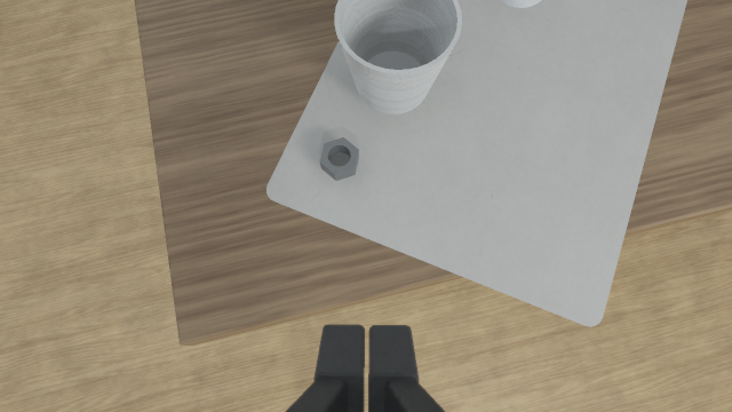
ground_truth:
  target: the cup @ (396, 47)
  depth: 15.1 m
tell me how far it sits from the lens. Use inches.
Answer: 15.1 m can't be right. It looks like about 15.1 inches.
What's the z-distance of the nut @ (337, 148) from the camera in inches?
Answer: The depth is 14.1 inches.
